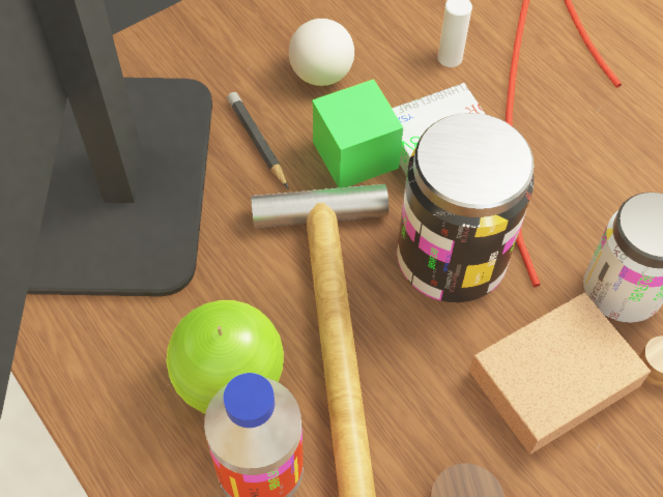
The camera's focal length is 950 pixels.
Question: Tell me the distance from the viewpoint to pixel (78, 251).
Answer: 29.8 inches

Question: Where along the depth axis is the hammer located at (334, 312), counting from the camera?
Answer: 28.1 inches

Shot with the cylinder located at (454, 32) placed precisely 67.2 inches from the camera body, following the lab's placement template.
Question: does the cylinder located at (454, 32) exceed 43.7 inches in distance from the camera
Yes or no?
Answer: yes

